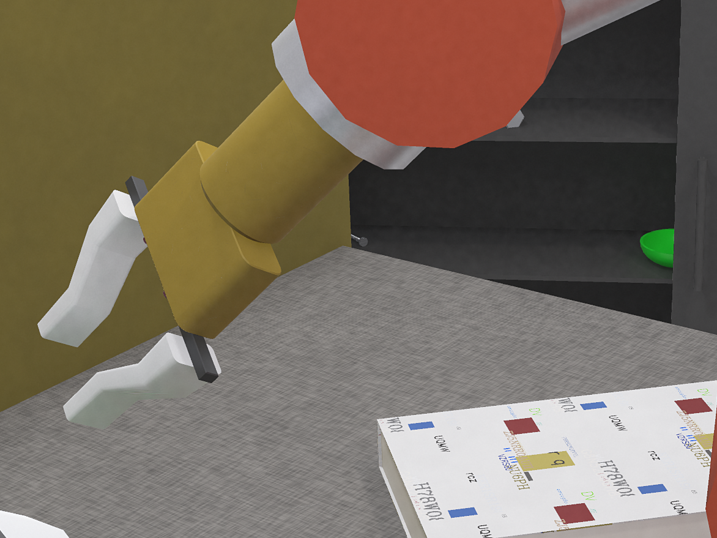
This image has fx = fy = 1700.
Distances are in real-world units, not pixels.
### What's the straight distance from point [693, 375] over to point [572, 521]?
Measured in 3D, the distance from point [693, 375] to point [572, 521] is 28.5 centimetres.

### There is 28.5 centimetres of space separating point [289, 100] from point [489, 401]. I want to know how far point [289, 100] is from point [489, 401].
Point [289, 100] and point [489, 401] are 28.5 centimetres apart.

